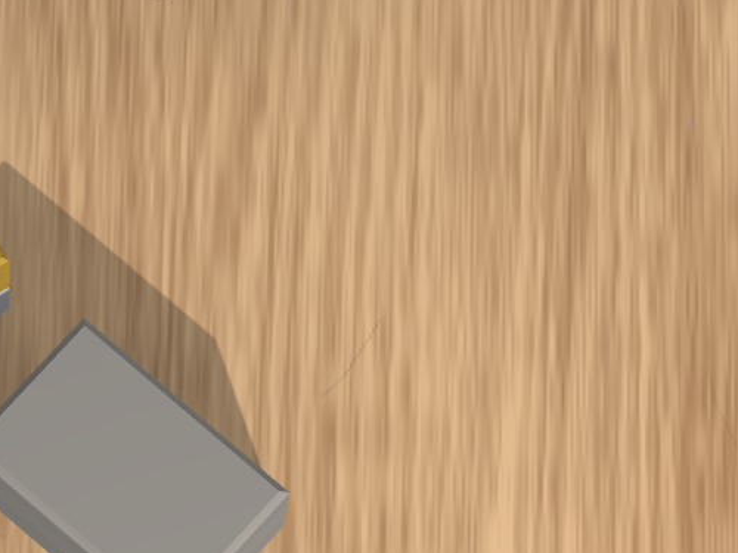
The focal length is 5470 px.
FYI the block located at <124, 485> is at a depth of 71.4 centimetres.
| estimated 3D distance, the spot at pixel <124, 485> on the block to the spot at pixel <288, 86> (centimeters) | 6.9 |
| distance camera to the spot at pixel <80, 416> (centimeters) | 71.7 |
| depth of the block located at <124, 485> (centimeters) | 71.4 |
